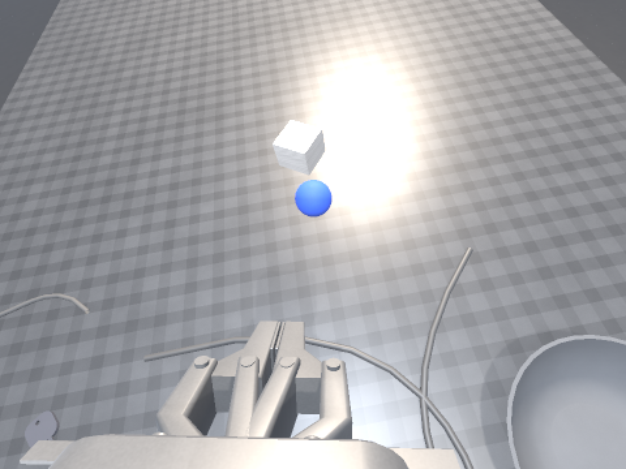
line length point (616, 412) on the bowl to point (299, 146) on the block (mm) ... 389
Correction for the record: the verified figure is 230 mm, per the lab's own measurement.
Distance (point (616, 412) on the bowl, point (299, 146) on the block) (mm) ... 230
